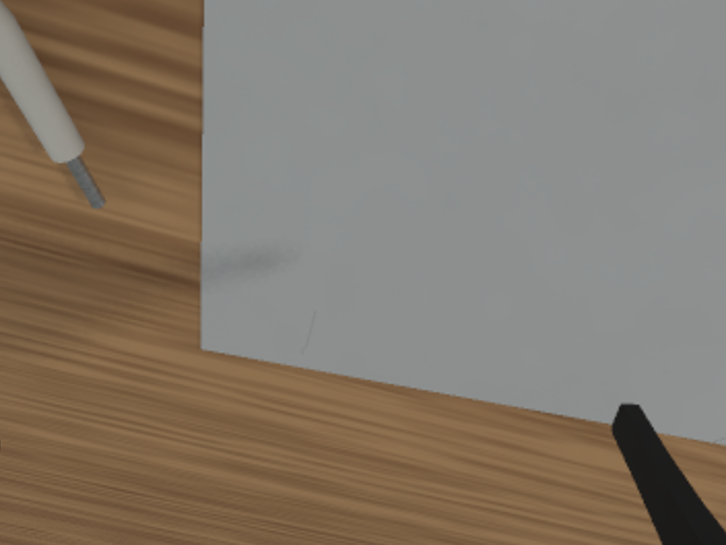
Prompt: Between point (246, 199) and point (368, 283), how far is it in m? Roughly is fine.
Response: 0.04 metres

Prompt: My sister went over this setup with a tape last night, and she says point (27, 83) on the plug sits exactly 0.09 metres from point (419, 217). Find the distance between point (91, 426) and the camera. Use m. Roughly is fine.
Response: 0.28 metres

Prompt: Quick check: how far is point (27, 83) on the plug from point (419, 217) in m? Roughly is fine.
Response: 0.09 metres

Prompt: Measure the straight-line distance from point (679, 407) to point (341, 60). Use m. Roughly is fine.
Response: 0.16 metres

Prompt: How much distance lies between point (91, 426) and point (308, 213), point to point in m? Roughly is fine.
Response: 0.17 metres

